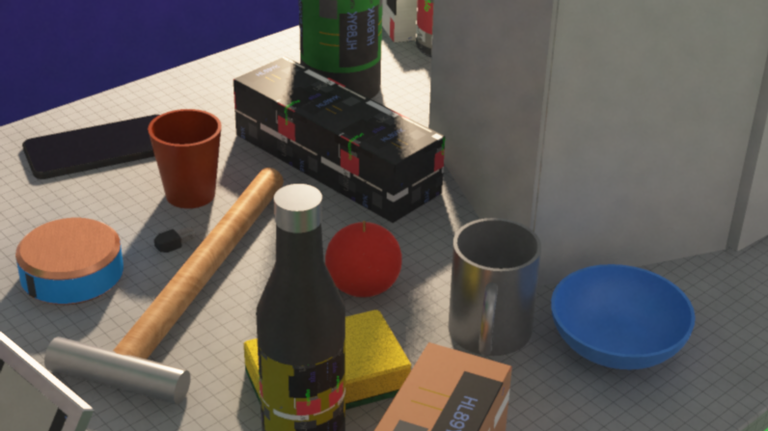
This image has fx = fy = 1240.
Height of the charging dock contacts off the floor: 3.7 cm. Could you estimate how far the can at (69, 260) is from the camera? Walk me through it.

Actual size ≈ 8.2 cm
Edge pixels: (18, 269), (121, 252)
Size in the image = √((121 − 18)² + (269 − 252)²) = 104 px
Distance from the camera = focal length × actual size / size in the image = 1240 × 8.2 / 104 = 97.8 cm
